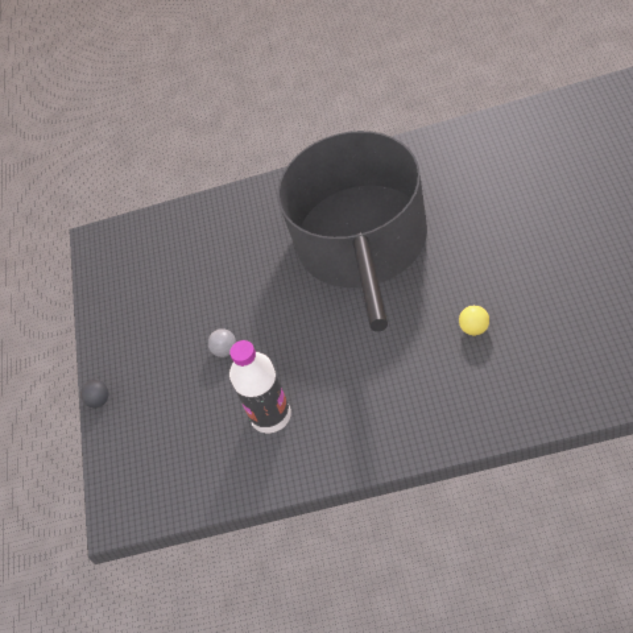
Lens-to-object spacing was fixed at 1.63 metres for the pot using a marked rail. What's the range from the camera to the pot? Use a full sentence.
In camera coordinates, the pot has a depth of 1.63 metres.
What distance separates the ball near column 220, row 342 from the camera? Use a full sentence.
The ball near column 220, row 342 is at a depth of 1.5 metres.
